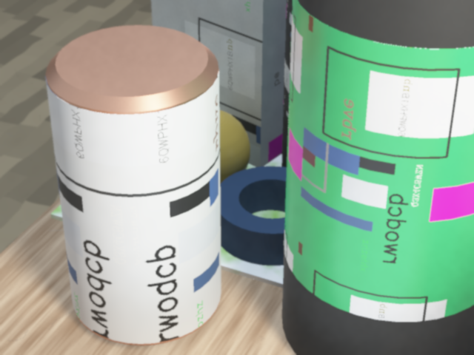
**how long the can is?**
5.2 in

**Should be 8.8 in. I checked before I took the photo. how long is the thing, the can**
8.8 in

